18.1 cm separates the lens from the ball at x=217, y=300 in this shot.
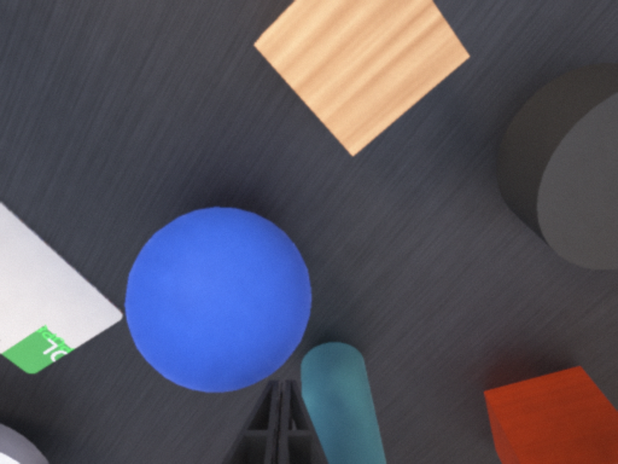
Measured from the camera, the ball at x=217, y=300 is 18.1 cm away.
